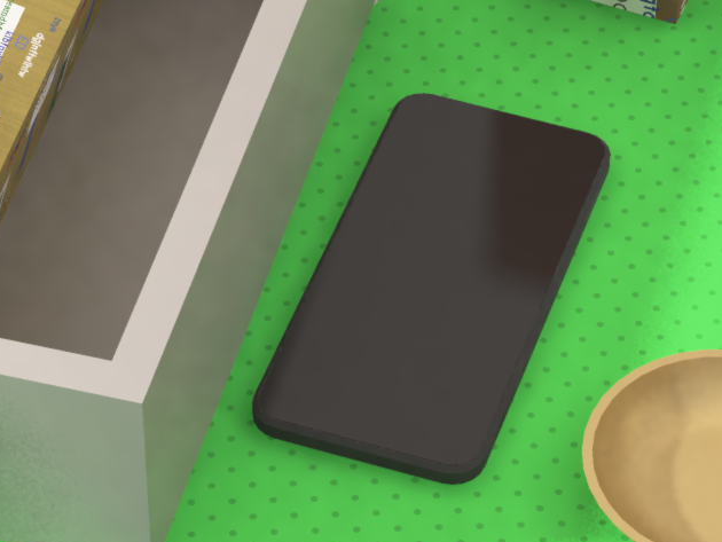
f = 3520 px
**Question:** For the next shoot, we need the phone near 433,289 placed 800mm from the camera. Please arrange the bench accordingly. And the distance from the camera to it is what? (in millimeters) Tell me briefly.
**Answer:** Its depth is about 1084mm.

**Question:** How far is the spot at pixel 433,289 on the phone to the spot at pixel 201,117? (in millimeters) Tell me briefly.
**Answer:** The distance is about 108mm.

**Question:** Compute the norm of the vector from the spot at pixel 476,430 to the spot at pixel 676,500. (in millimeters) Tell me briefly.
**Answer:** I get 63mm.

